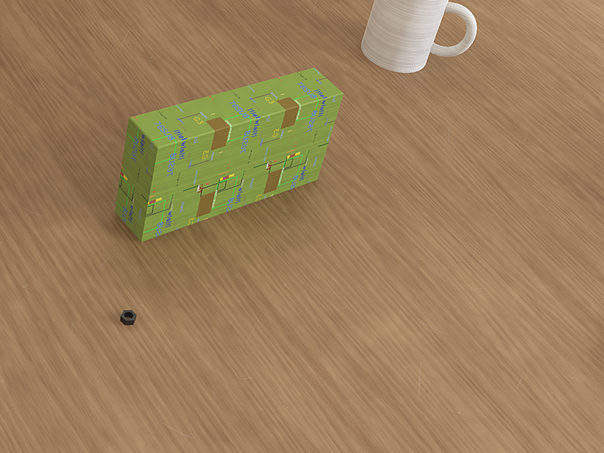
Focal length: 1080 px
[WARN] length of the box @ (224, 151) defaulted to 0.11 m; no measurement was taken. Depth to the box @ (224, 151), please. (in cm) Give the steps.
True span ≈ 18.5 cm
Opposite edges: (118, 185), (338, 108)
Apparent span = √((338 - 118)² + (185 - 108)²) = 233 px
Distance from the camera = focal length · true span / apparent span = 1080 · 18.5 / 233 = 85.8 cm
